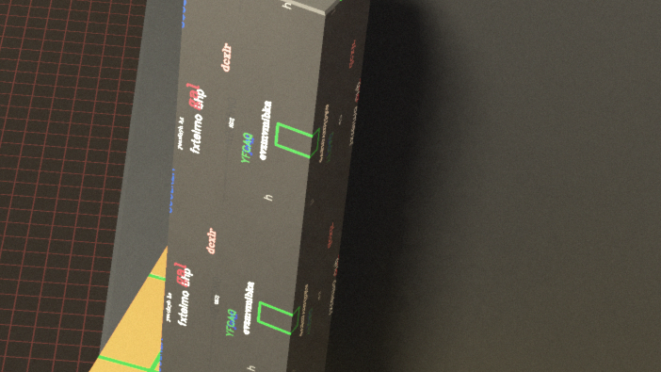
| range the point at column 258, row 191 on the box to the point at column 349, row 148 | 3.6 centimeters. |
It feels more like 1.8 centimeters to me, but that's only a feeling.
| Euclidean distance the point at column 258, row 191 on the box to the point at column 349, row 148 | 3.6 centimeters. |
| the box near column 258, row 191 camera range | 71.6 centimeters. |
